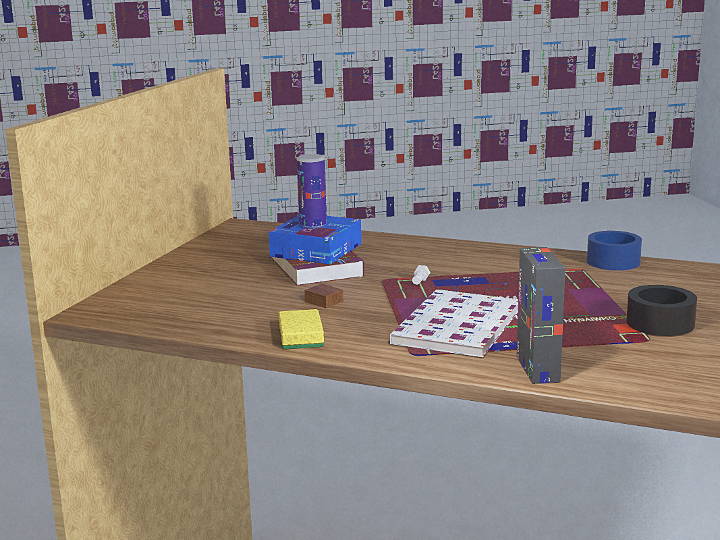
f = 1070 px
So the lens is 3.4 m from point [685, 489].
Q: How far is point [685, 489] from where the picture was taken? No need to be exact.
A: From what you told me, 3.4 m.
